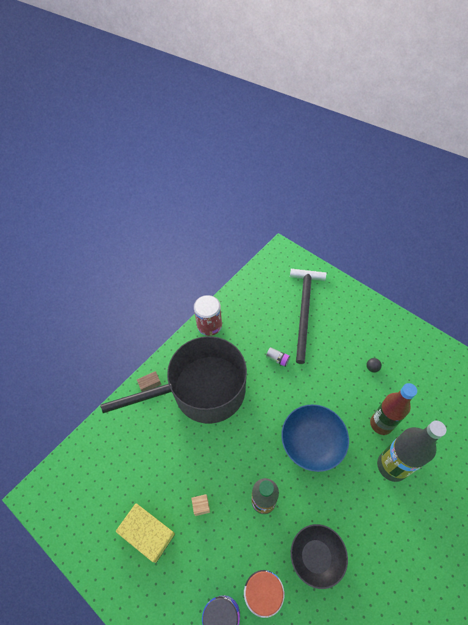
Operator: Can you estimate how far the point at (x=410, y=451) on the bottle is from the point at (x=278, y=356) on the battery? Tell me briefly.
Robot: Somewhere around 0.425m.
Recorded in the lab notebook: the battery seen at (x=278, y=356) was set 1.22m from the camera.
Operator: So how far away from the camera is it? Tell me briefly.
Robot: That's 1.22m.
